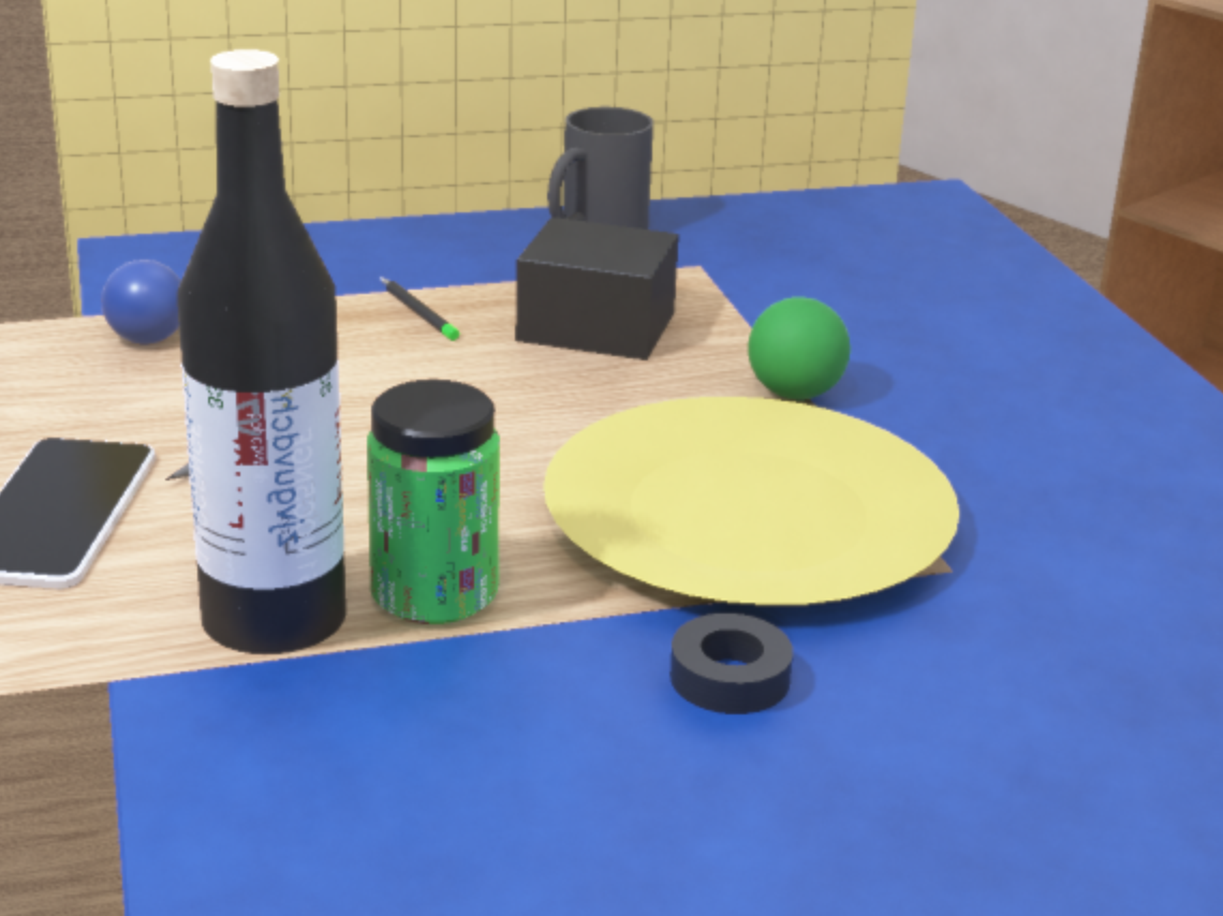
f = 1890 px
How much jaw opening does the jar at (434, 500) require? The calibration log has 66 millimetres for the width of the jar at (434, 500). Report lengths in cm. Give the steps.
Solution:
Physical size = 6.6 cm (your figure)
Answer: 6.6 cm
